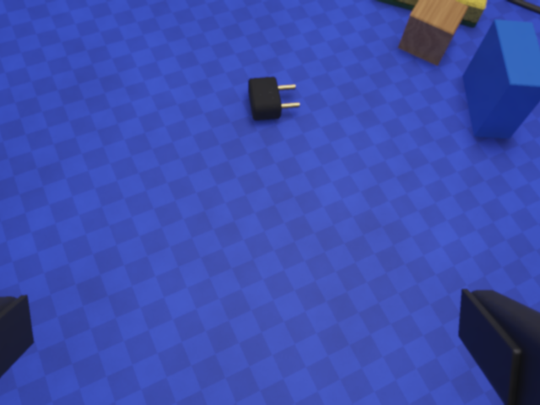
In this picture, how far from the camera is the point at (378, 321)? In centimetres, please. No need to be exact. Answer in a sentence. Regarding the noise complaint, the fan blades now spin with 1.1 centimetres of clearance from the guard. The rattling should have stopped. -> In camera coordinates, the point at (378, 321) has a depth of 36 centimetres.
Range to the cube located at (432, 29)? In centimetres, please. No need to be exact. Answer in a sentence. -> The cube located at (432, 29) sits 44 centimetres from the camera.
